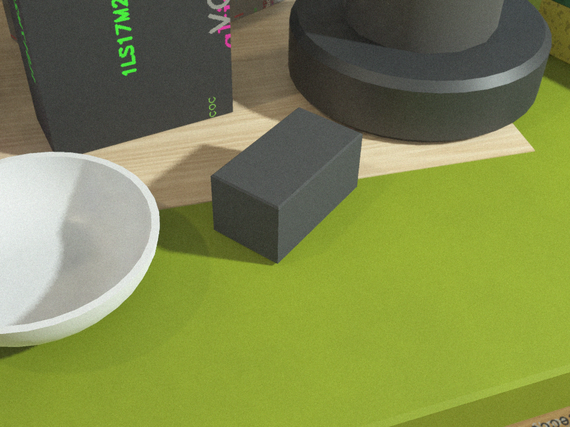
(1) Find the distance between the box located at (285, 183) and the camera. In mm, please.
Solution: 292 mm
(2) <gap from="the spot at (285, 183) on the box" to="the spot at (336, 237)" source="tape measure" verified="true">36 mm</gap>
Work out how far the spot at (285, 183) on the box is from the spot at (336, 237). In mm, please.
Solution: 36 mm
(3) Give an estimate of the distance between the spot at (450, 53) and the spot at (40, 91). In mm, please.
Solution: 178 mm
